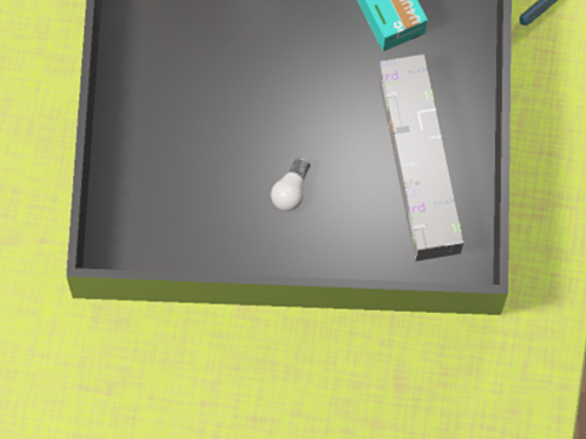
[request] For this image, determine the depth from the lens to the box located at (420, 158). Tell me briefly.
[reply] 2.26 m from the camera.
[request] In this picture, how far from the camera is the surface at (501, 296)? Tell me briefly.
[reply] 2.2 m, roughly.
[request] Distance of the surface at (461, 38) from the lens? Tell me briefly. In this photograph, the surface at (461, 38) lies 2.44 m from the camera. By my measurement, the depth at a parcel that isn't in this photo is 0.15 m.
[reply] 2.44 m, as you mentioned.
